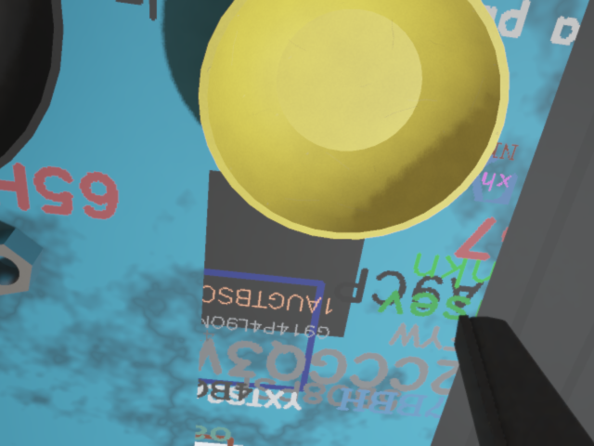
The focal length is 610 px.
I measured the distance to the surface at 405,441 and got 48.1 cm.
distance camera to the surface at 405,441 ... 48.1 cm.
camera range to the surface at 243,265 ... 39.3 cm.
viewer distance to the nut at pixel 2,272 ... 38.9 cm.
